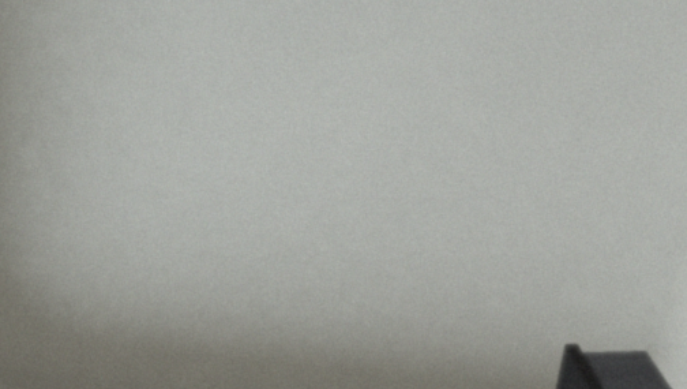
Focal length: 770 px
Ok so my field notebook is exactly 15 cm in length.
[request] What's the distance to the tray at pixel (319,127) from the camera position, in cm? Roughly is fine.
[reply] 19
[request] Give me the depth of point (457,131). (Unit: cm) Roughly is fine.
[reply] 19
